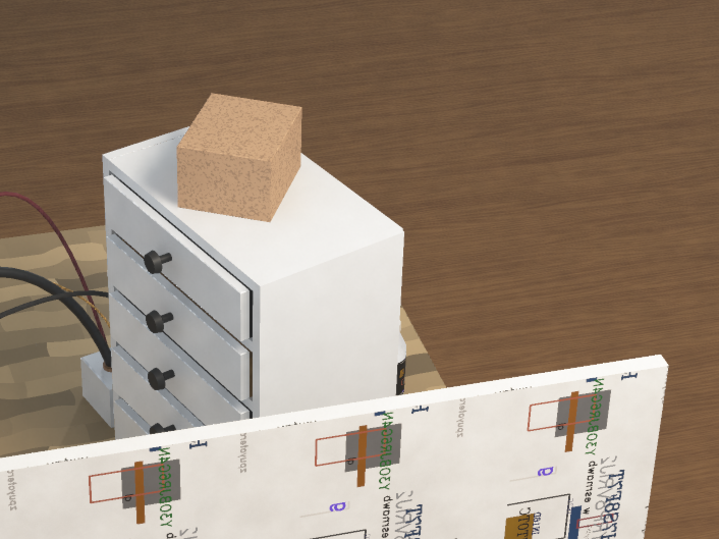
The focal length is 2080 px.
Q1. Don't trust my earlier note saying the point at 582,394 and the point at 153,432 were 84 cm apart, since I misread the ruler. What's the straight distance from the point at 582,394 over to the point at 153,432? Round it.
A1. approx. 64 cm

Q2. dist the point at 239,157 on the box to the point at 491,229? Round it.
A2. approx. 233 cm

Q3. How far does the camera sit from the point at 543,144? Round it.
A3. approx. 496 cm

